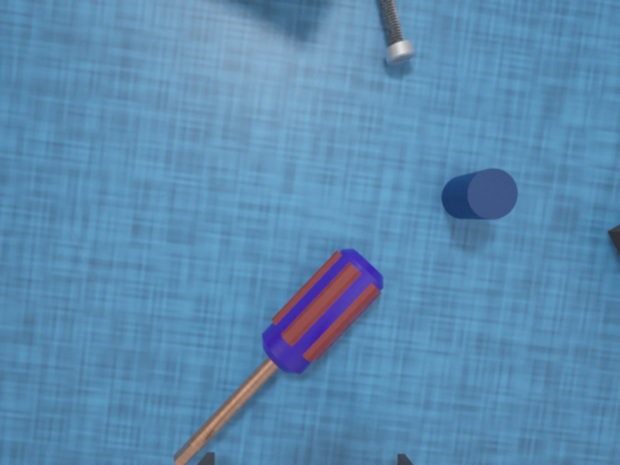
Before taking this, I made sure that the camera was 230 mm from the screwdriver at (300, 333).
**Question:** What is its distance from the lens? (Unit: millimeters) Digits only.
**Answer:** 230

